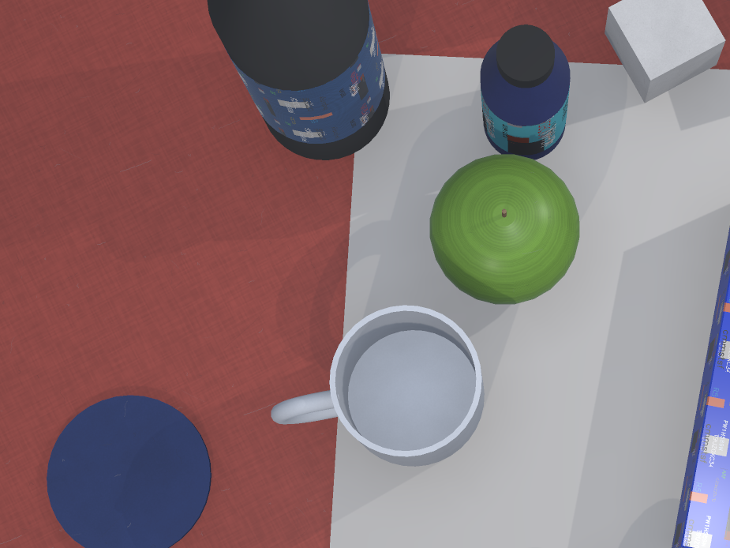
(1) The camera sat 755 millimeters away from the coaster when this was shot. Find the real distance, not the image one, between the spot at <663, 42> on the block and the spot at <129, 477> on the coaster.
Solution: About 283 millimeters.
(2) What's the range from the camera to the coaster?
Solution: 755 millimeters.
